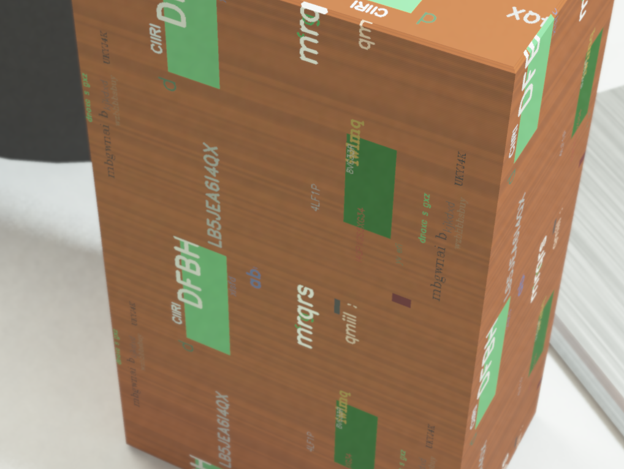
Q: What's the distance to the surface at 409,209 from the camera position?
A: 29.1 centimetres.
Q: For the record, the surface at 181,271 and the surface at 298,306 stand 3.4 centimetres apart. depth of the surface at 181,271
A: 36 centimetres.
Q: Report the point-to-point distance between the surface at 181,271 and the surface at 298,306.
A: 3.4 centimetres.
